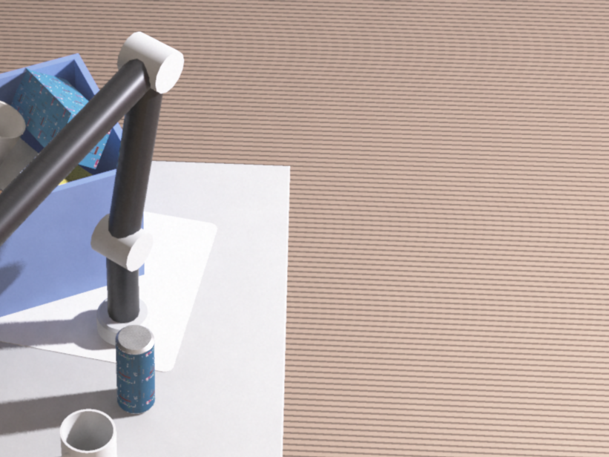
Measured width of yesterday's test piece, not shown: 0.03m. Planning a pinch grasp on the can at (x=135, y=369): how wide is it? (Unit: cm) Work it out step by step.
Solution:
Depth ≈ 287.5 cm
Edge pixels: (116, 369), (154, 369)
Apparent size = 154 - 116 = 38 px
Focal length ≈ 2120 px
Actual size = depth · apparent size / focal length = 287.5 · 38 / 2120 = 5.2 cm
